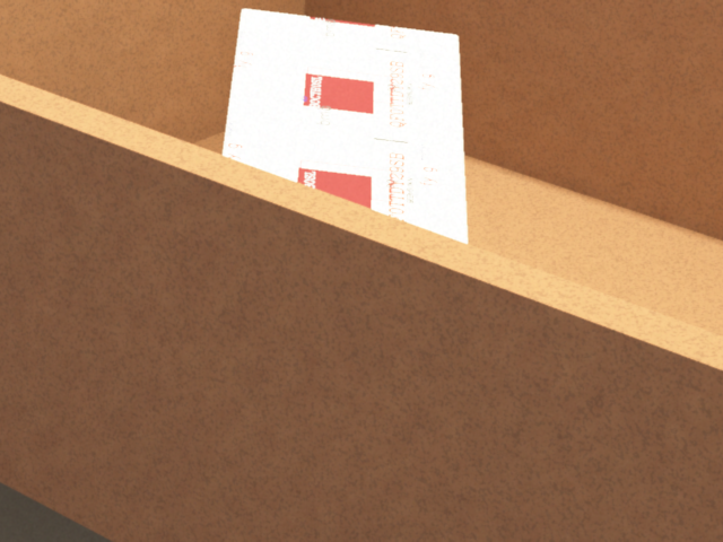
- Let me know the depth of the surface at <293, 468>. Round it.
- 0.56 m.
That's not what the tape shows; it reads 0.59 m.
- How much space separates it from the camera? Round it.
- 0.59 m.
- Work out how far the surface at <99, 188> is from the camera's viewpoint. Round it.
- 0.61 m.
